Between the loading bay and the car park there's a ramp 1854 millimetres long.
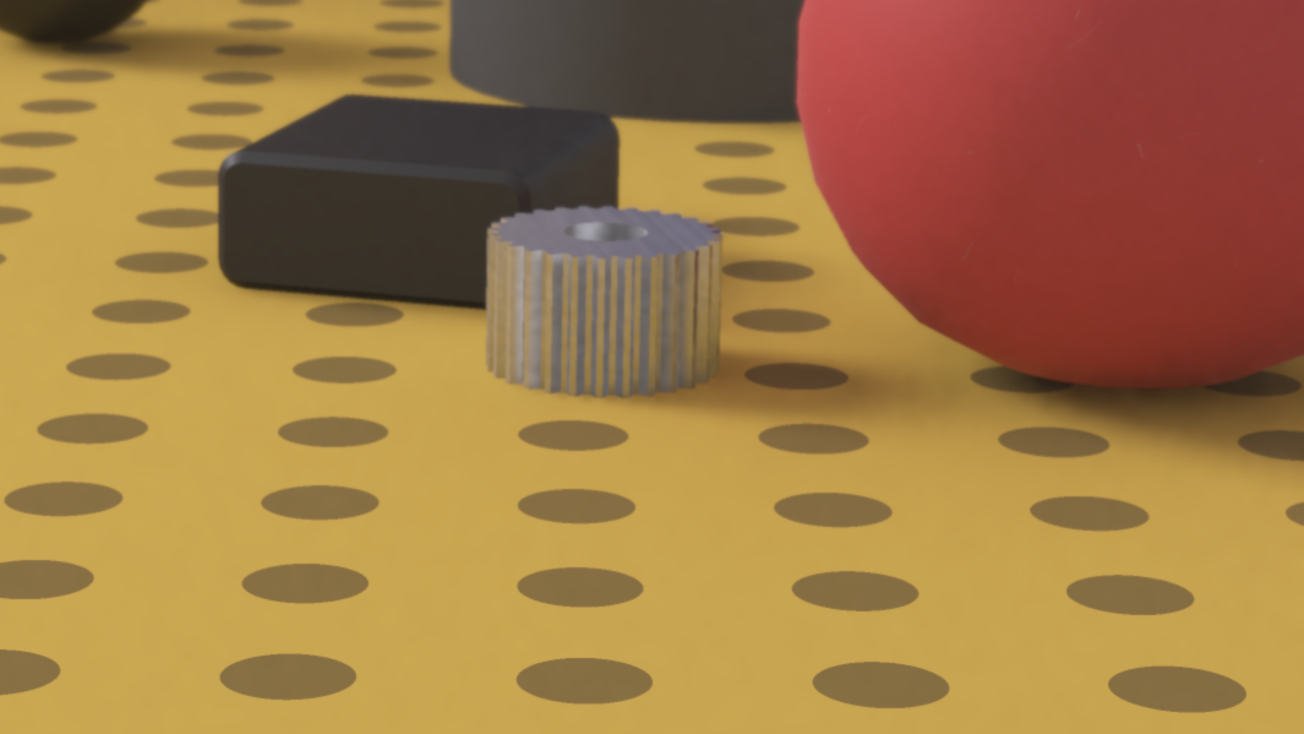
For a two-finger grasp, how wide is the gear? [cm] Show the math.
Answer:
Distance from the camera ≈ 43.5 cm
Opposite edges: (488, 300), (720, 303)
Span in the image = √((720 − 488)² + (303 − 300)²) = 232 px
Focal length ≈ 3710 px
Physical span = distance from the camera × span in the image ÷ focal length = 43.5 × 232 ÷ 3710 = 2.7 cm
